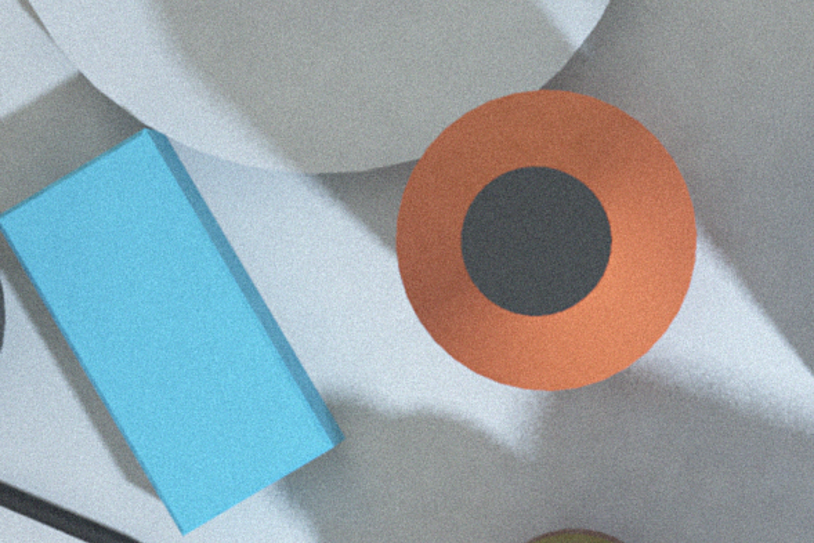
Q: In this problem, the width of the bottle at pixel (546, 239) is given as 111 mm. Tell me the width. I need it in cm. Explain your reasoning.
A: Physical size = 11.1 cm, as given
So the width is 11.1 cm.
